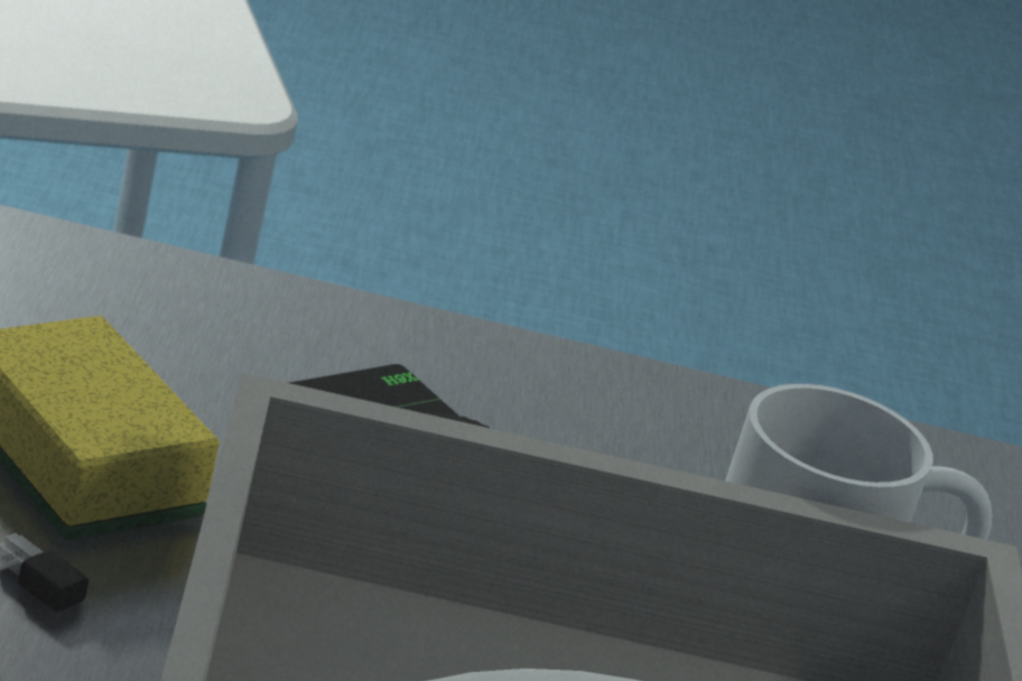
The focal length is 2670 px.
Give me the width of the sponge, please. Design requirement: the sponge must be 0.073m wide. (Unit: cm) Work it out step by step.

Distance: about 105.6 cm
Endpoints: (16, 482), (152, 369)
Size in the image = sqrt((152 - 16)^2 + (482 - 369)^2) = 177 px
True size = distance * size in the image / focal length = 105.6 * 177 / 2670 = 7.0 cm
